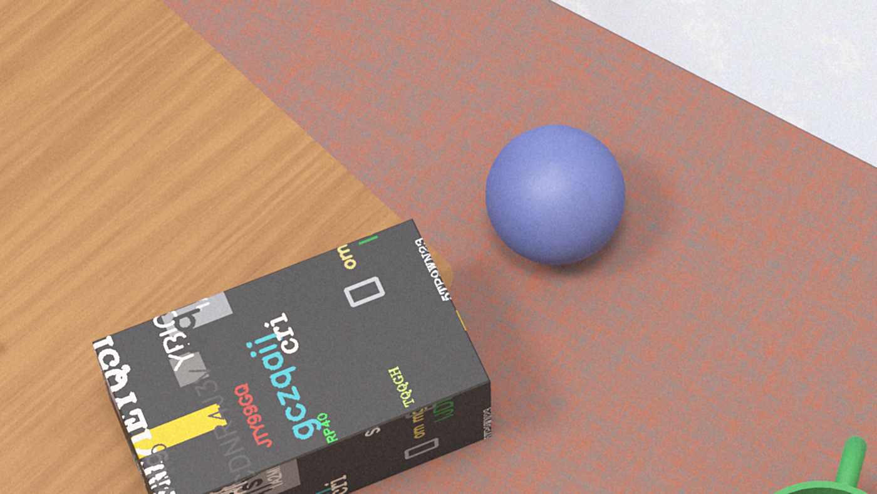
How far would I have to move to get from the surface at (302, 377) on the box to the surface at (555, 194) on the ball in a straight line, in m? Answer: 0.15 meters
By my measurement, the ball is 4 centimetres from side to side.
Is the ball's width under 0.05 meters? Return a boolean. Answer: true
